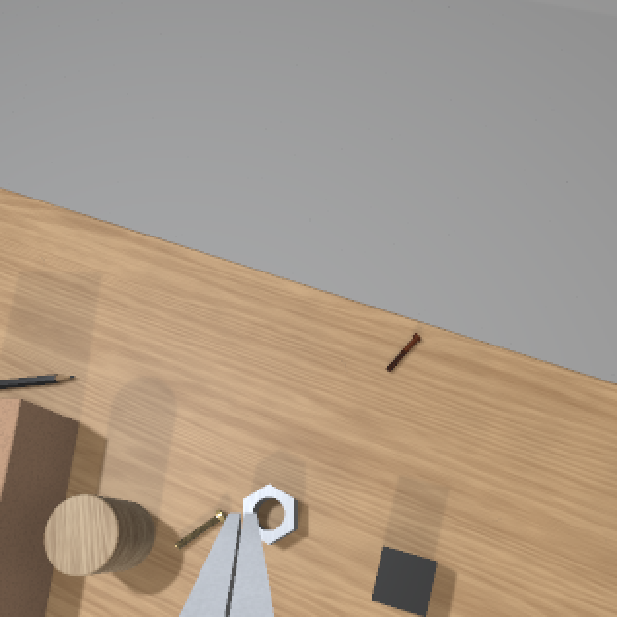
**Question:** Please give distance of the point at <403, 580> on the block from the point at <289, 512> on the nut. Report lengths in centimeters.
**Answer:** 9.4

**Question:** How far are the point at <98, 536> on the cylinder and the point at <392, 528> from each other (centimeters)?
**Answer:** 21.2

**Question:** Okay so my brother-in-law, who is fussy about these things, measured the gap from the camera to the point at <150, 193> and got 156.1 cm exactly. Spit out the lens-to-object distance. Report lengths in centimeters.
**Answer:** 156.1

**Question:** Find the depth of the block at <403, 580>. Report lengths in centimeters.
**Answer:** 38.5

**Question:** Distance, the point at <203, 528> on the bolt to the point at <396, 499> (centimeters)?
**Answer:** 16.1

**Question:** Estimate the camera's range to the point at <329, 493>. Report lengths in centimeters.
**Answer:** 45.2

